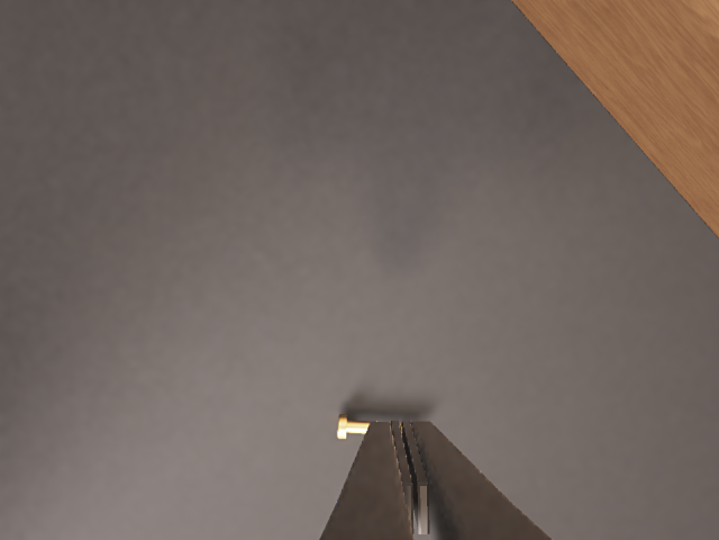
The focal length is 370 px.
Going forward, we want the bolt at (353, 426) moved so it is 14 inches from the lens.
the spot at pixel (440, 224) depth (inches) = 7.4
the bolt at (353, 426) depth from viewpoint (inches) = 7.1
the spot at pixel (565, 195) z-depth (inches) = 7.4
